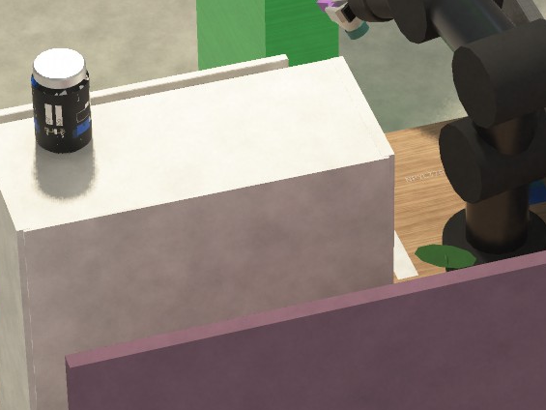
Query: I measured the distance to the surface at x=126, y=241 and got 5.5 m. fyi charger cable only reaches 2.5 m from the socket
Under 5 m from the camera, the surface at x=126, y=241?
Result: No.
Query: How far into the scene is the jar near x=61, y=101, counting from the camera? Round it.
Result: ~5.5 m.
